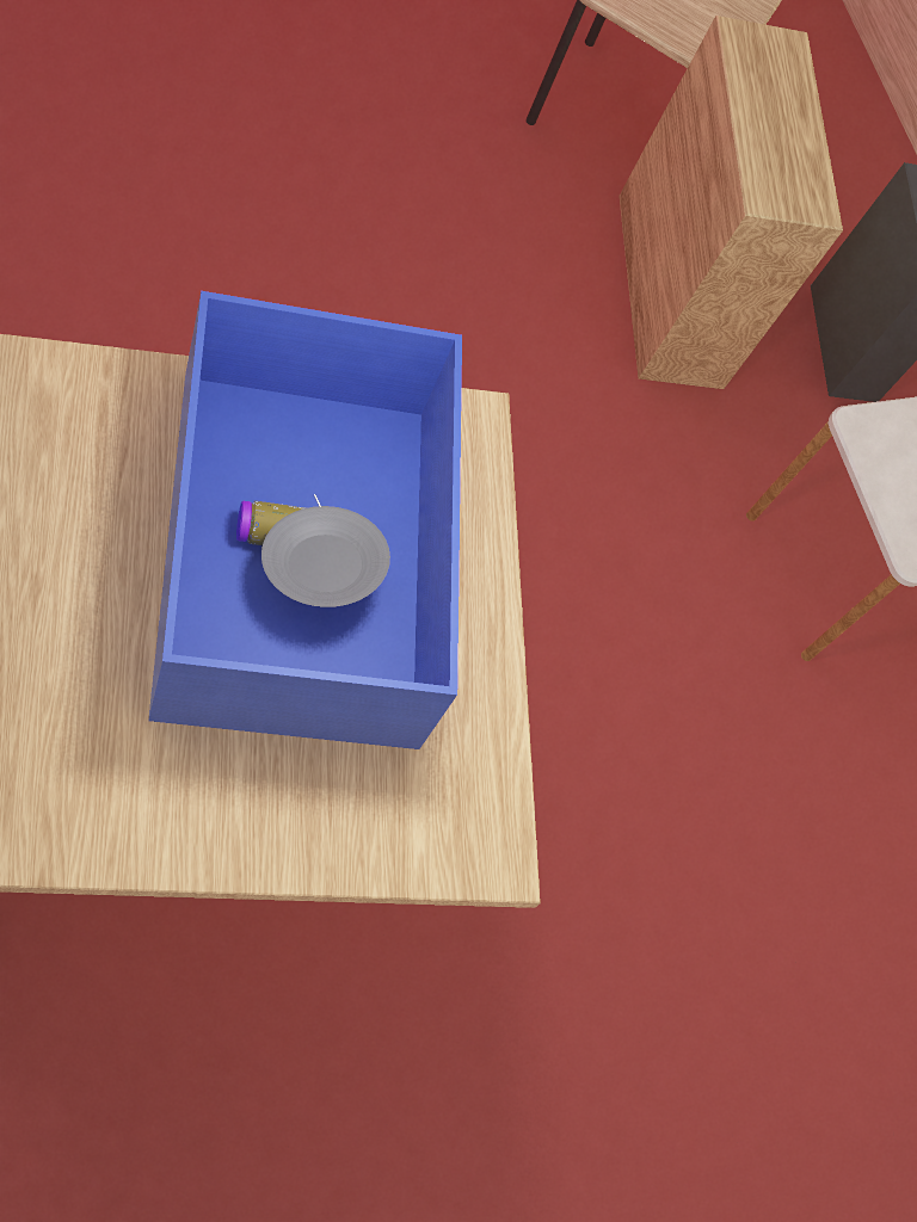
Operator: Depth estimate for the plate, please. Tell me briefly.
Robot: Somewhere near 2.3 m.
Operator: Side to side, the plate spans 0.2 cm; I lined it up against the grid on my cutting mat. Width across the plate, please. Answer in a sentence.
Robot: It looks closer to 0.2 m, so I'd double-check that 0.2 cm.
